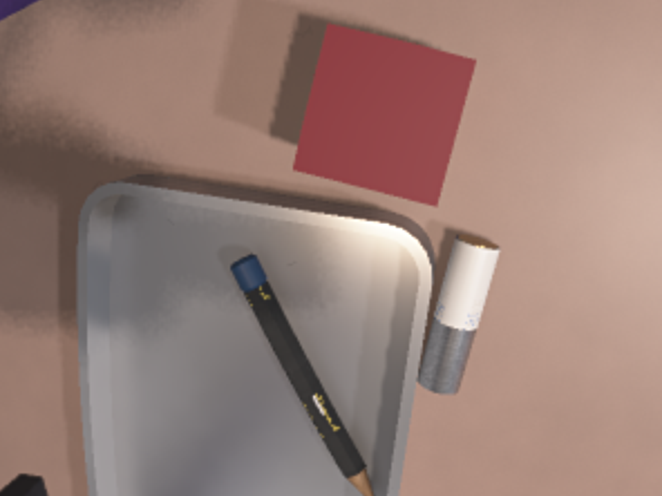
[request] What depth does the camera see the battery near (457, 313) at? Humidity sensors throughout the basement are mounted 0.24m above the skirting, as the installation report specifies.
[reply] about 0.206m
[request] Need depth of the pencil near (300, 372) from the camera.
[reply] about 0.222m
